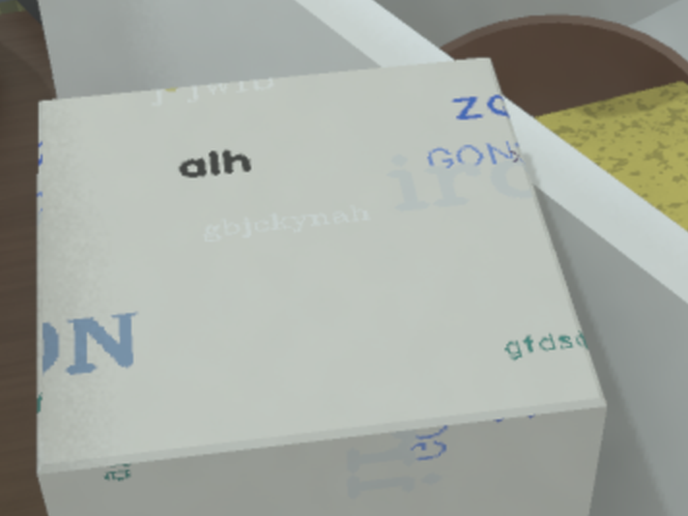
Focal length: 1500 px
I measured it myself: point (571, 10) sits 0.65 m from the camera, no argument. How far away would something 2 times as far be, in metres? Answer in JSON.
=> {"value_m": 1.3}
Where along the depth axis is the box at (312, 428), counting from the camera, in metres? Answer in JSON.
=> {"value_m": 0.222}
